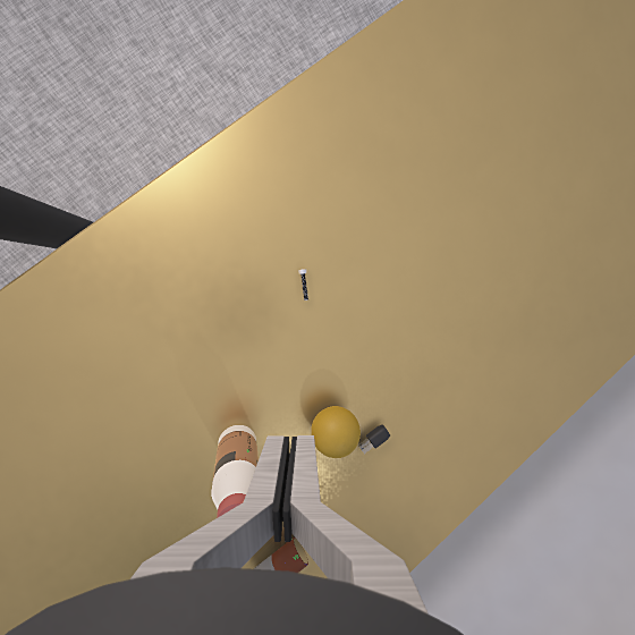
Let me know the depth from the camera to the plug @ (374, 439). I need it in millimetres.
407 millimetres
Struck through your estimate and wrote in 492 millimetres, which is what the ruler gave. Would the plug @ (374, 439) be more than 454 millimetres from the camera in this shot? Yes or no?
yes
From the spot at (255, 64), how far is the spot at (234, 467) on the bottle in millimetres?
1469 millimetres
